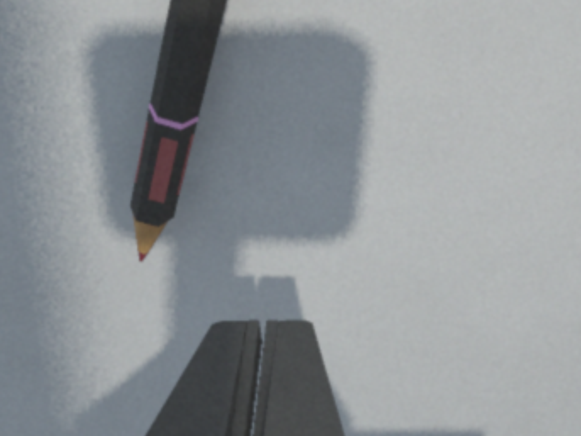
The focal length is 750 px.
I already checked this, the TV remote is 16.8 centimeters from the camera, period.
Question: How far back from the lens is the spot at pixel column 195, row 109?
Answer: about 14.8 centimeters

